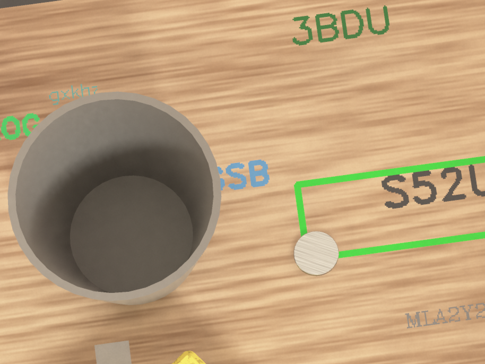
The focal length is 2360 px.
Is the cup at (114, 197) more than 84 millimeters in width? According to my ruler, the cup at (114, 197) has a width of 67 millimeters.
nope
